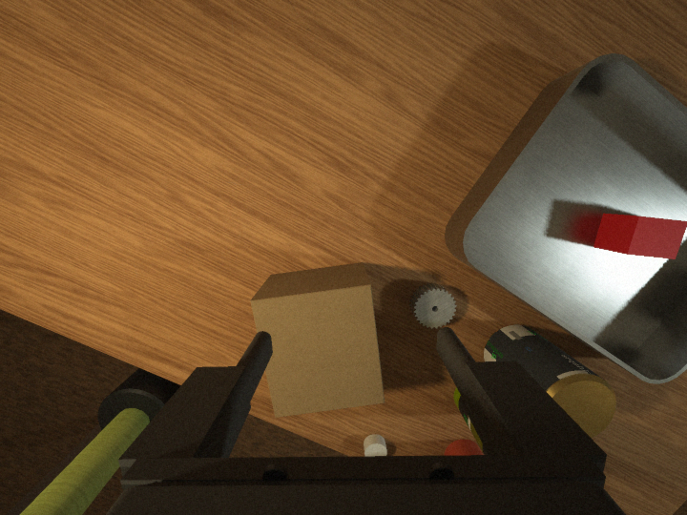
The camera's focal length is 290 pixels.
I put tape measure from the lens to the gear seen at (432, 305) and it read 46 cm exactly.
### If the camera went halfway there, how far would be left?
23 cm

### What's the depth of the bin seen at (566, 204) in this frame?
45.6 cm

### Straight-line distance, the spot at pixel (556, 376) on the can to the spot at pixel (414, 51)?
47.3 cm

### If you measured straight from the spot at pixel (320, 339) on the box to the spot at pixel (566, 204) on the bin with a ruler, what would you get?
43.2 cm

